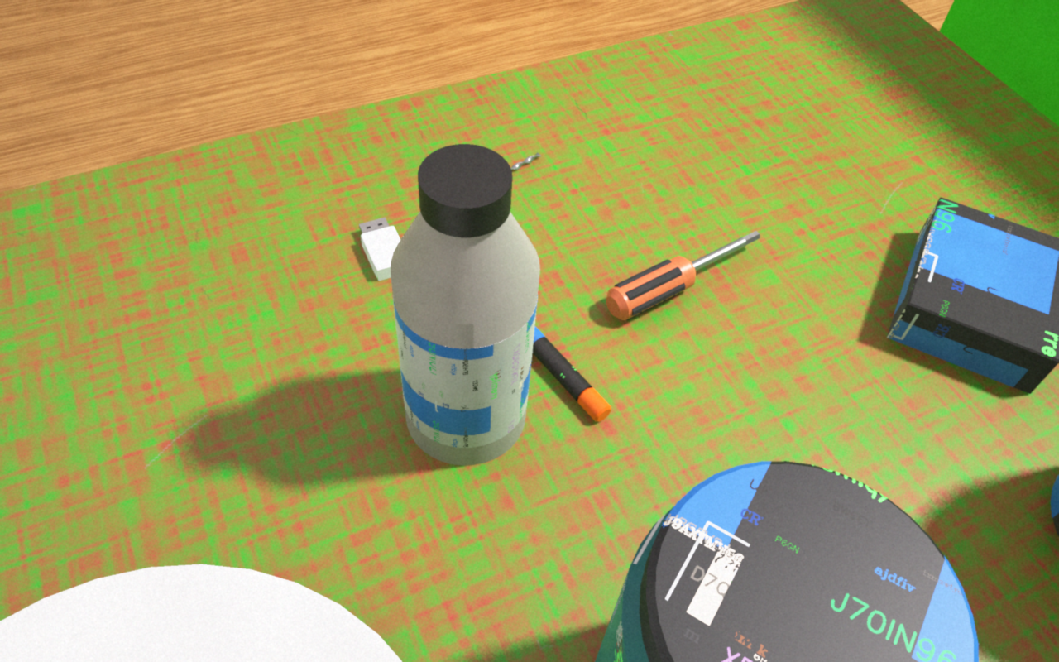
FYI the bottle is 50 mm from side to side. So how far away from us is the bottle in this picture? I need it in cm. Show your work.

Actual size ≈ 5.0 cm (as stated)
Opposite edges: (394, 304), (536, 304)
Size in pixels = 536 − 394 = 142 px
Focal length ≈ 870 px
Depth = focal length × actual size ÷ size in pixels = 870 × 5.0 ÷ 142 = 30.6 cm
